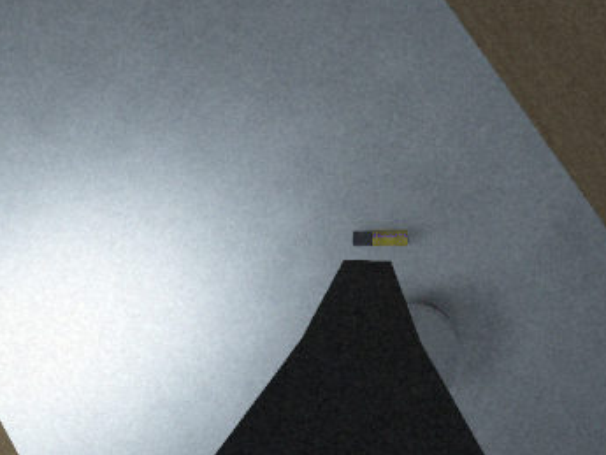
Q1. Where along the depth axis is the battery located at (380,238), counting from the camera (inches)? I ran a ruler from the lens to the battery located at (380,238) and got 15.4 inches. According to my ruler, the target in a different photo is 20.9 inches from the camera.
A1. 15.4 inches

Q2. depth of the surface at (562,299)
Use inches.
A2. 14.7 inches

